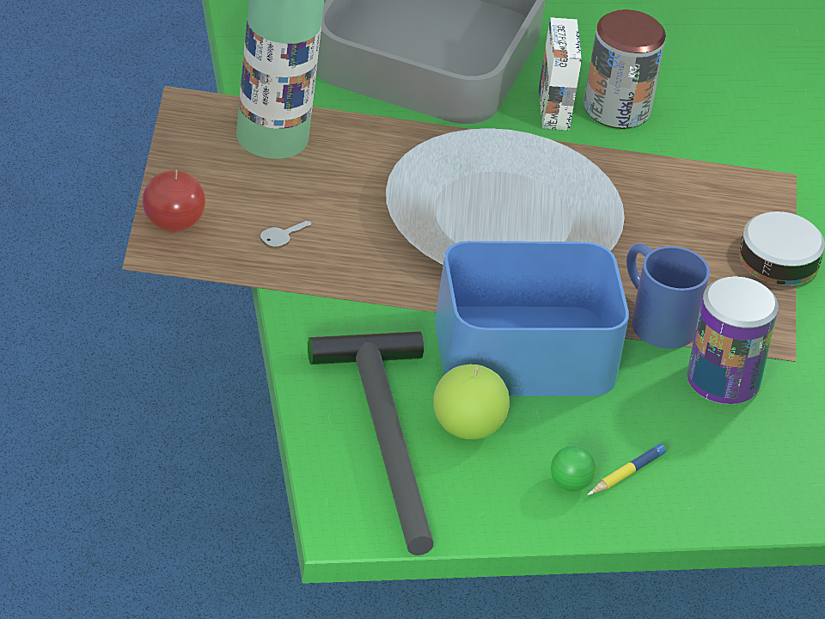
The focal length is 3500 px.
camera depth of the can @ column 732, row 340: 3.38 m.
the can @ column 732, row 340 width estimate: 0.07 m.
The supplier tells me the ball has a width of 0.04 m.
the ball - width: 0.04 m.
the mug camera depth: 3.34 m.
